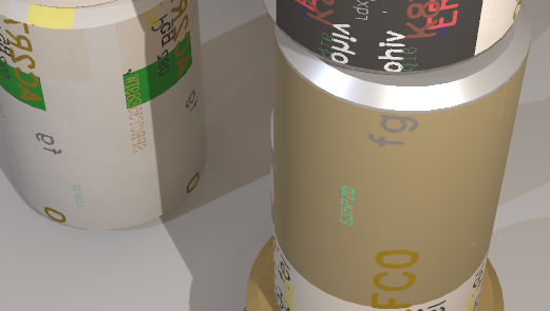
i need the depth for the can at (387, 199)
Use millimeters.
314mm
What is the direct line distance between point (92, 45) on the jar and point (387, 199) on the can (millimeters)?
154mm
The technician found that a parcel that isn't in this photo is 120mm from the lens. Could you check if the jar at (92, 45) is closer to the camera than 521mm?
Yes
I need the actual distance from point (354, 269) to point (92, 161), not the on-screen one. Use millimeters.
163mm
